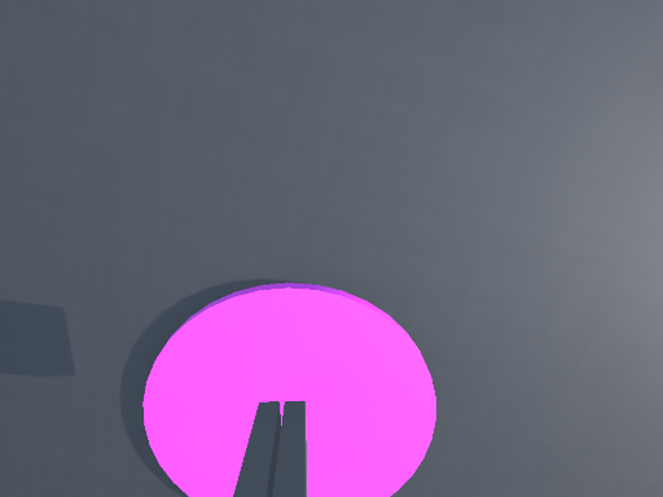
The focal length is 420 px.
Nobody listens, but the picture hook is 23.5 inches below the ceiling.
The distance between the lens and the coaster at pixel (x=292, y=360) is 5.2 inches.
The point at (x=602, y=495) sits 6.2 inches from the camera.
